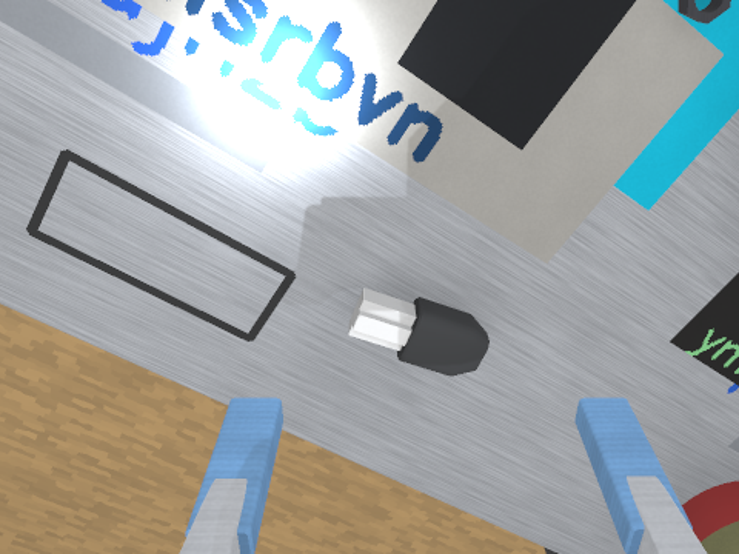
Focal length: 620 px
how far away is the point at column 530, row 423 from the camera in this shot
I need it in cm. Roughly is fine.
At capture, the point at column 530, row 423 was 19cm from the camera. 19cm.
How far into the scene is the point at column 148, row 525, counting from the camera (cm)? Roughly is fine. 149cm.
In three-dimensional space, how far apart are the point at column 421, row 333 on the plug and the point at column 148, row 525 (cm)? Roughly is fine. 154cm.
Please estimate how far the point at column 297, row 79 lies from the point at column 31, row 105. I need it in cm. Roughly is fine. 6cm.
